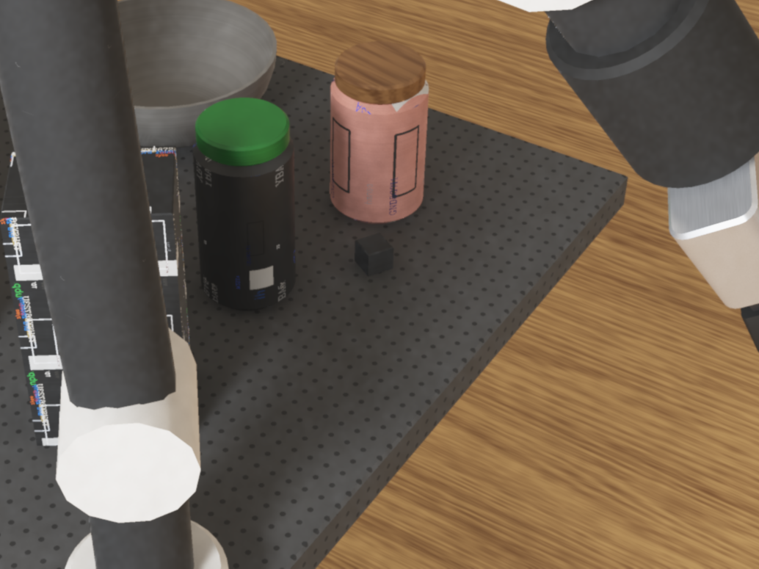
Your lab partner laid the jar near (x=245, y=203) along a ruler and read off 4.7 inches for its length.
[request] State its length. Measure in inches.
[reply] It's 4.7 inches long.
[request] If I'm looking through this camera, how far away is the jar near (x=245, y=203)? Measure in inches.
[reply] 31.8 inches from the camera.
